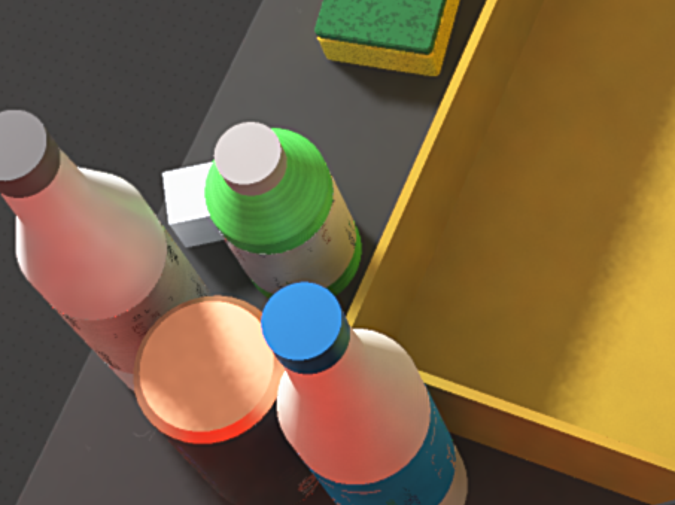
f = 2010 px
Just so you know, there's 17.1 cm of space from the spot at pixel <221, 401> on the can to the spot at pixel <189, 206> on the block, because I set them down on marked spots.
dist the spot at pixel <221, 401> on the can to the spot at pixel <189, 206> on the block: 17.1 cm.
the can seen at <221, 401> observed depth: 87.5 cm.
